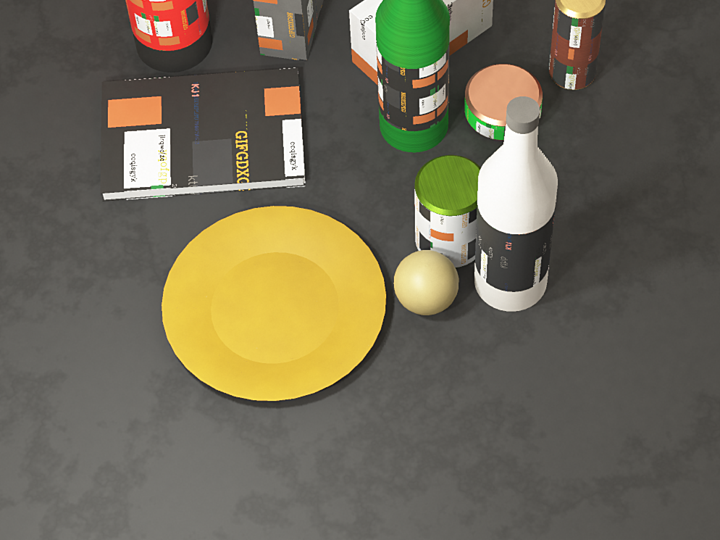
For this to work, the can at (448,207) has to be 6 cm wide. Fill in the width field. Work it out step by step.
Distance from the camera ≈ 179.1 cm
Endpoints: (415, 208), (475, 212)
Size in pixels = sqrt((475 - 415)^2 + (212 - 208)^2) = 60 px
Focal length ≈ 1780 px
True size = distance from the camera * size in pixels / focal length = 179.1 * 60 / 1780 = 6.0 cm
